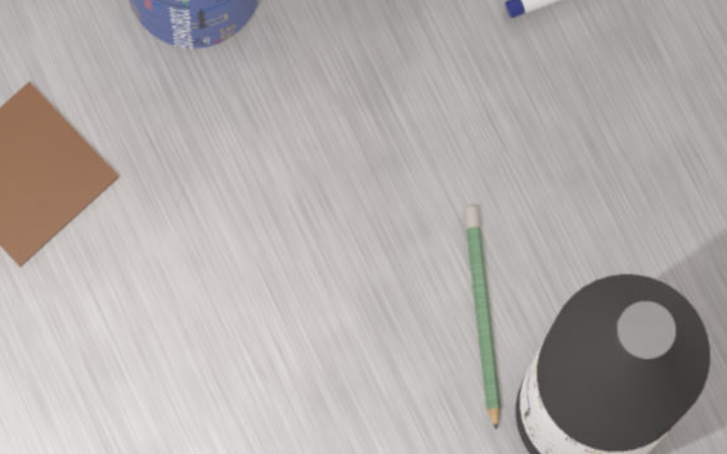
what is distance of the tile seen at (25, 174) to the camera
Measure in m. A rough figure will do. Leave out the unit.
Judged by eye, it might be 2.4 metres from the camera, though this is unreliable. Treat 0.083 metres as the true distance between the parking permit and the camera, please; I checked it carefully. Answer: 1.9
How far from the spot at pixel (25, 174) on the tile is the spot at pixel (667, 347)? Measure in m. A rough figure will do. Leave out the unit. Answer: 0.5
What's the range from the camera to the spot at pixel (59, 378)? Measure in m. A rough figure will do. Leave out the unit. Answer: 1.9
